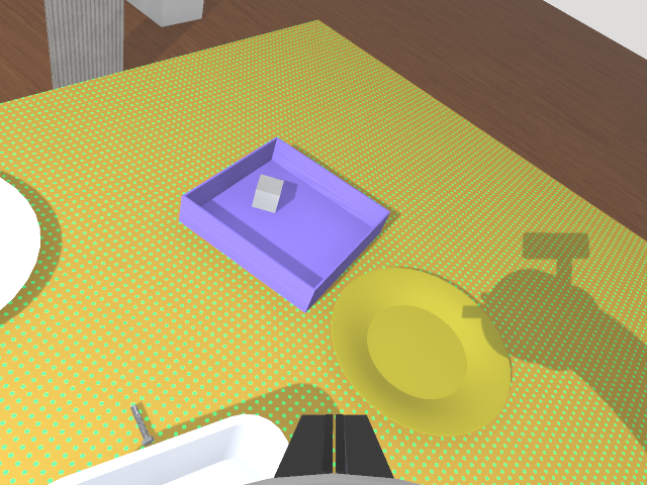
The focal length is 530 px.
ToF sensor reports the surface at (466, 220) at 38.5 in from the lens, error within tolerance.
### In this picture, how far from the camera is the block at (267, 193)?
32.3 in

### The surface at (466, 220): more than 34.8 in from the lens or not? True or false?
True

